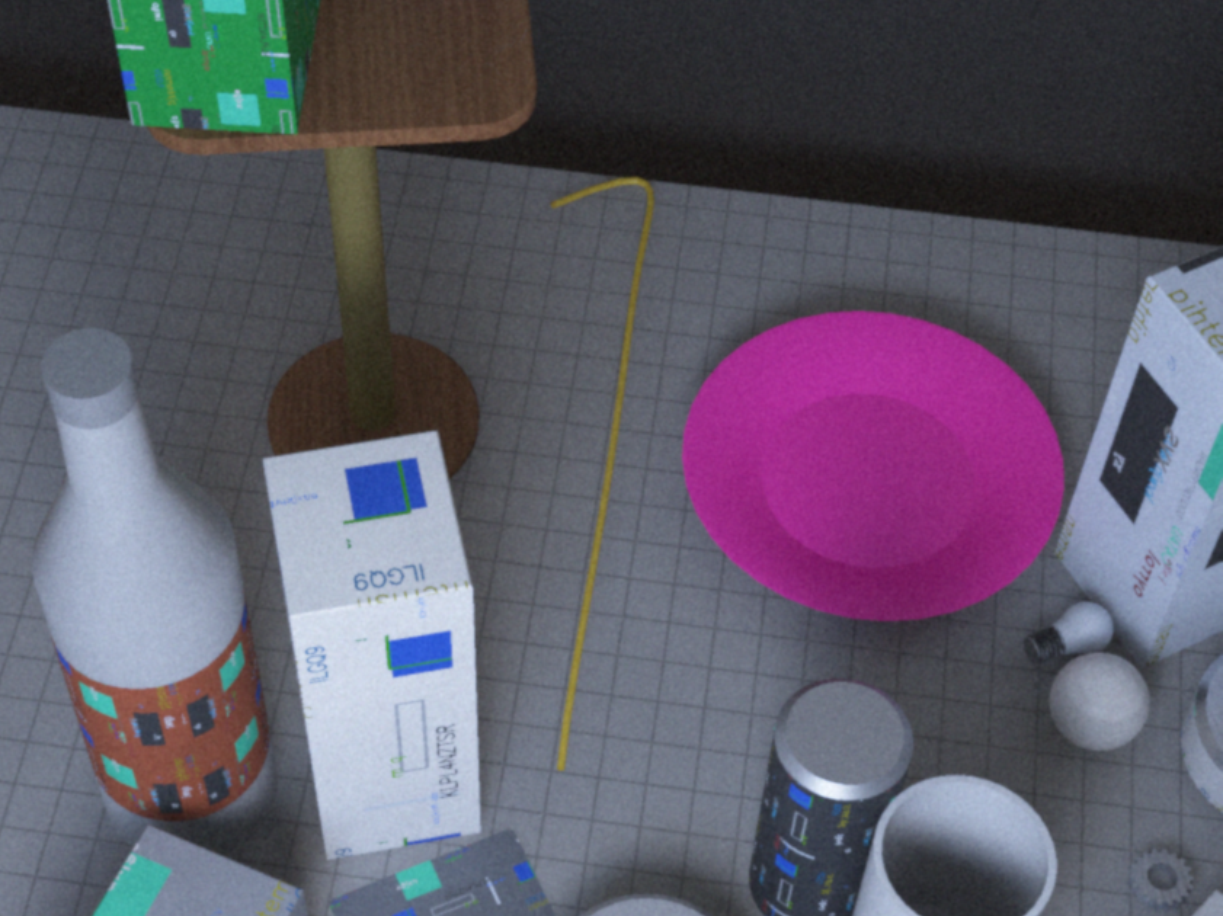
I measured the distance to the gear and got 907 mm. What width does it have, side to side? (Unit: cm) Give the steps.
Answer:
Distance from the camera = 90.7 cm (as stated)
Edges: (1131, 866), (1189, 895)
Apparent size = √((1189 − 1131)² + (895 − 866)²) = 65 px
Focal length ≈ 2370 px
True size = distance from the camera × apparent size / focal length = 90.7 × 65 / 2370 = 2.5 cm
